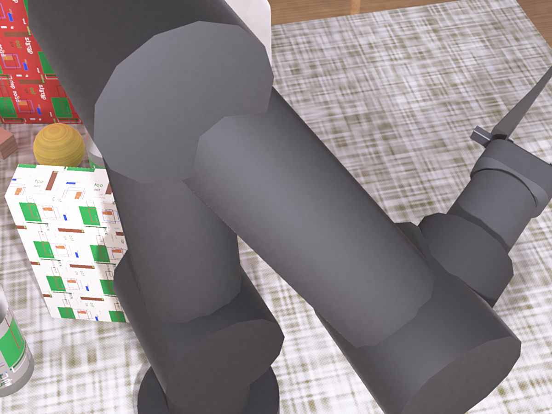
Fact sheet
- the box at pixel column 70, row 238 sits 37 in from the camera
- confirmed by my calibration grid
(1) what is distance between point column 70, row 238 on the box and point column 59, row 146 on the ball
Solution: 12 in
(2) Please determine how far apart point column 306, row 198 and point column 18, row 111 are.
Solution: 34.3 in
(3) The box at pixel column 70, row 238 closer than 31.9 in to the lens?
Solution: nope
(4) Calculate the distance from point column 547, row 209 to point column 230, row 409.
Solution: 23.7 in
